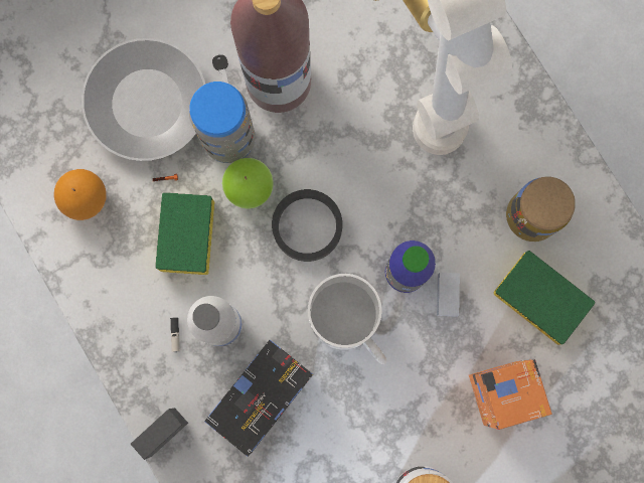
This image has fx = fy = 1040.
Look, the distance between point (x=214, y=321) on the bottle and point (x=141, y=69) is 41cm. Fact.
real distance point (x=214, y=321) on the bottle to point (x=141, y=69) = 41cm.
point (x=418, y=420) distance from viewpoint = 135cm.
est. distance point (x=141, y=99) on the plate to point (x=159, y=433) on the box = 45cm.
